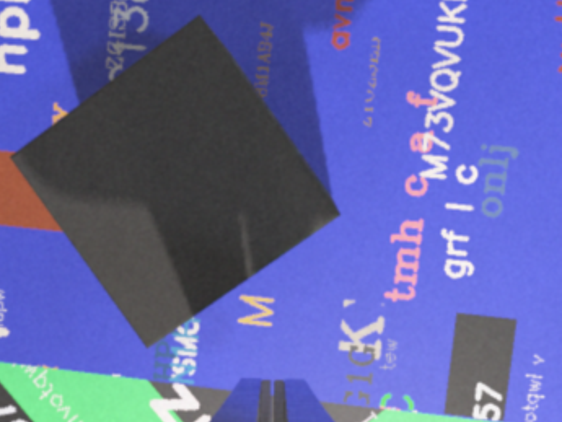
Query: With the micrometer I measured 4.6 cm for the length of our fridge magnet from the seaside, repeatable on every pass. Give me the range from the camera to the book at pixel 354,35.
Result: 17.6 cm
